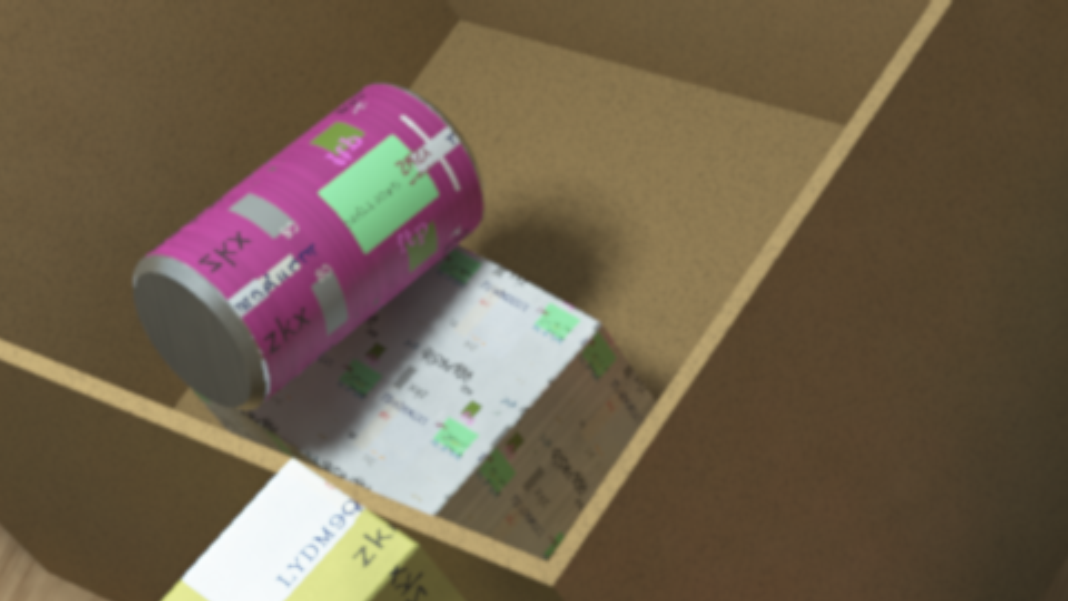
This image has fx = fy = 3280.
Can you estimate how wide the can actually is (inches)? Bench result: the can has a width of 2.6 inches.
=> 2.6 inches
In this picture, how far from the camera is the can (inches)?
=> 45.7 inches
